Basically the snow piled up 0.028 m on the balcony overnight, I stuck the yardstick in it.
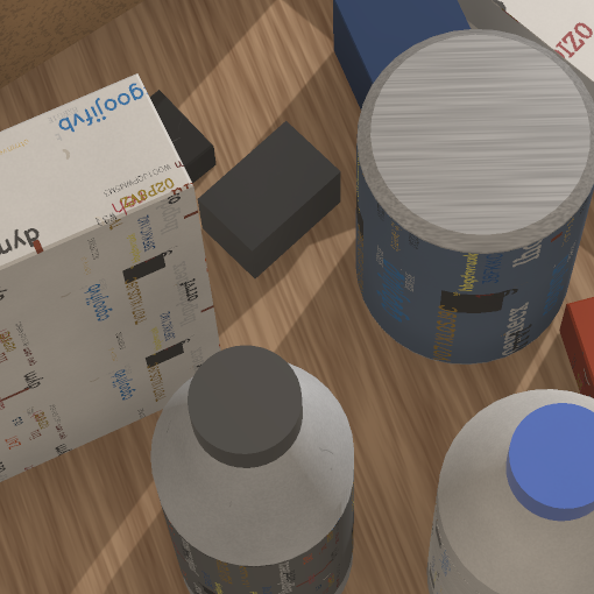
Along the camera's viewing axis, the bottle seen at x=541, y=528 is 0.608 m out.
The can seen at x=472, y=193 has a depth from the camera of 0.652 m.
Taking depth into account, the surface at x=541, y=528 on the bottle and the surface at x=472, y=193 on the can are 0.106 m apart.
